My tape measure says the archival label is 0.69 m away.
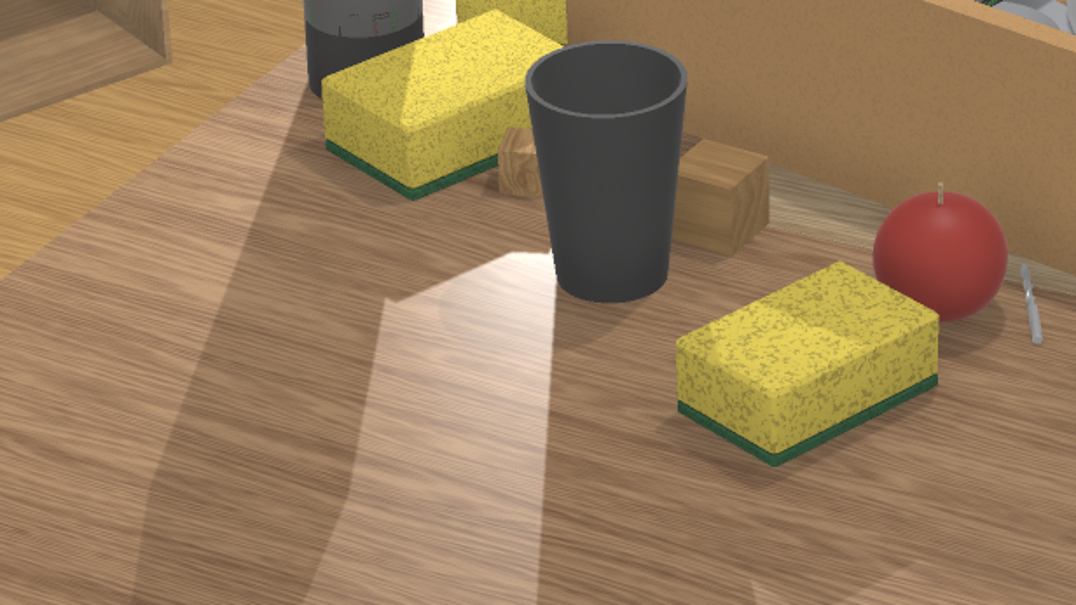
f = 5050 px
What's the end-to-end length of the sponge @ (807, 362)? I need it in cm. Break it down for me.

Distance from the camera ≈ 229.0 cm
Opposite edges: (692, 419), (925, 307)
Size in the image = √((925 − 692)² + (419 − 307)²) = 259 px
True size = distance from the camera × size in the image ÷ focal length = 229.0 × 259 ÷ 5050 = 11.7 cm
